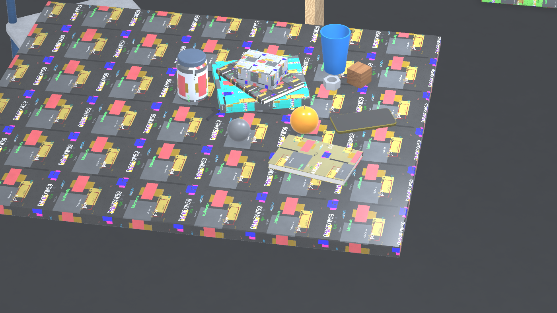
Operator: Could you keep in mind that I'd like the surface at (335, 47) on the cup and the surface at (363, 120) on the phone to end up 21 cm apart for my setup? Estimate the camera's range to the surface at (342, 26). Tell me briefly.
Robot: About 419 cm from the camera.
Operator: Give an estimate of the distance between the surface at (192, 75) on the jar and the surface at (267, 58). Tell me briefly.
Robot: Roughly 21 cm in a straight line.
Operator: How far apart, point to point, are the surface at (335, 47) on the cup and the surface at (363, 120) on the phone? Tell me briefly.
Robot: Roughly 24 cm in a straight line.
